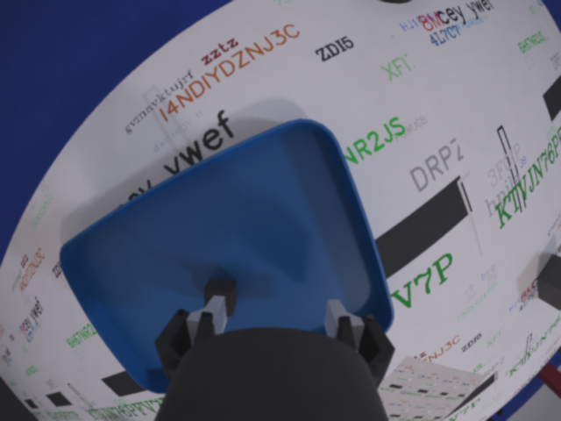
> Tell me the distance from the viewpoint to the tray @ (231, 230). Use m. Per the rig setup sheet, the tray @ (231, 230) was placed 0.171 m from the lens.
0.171 m
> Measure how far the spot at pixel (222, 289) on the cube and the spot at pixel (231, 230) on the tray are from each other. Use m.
approximately 0.043 m
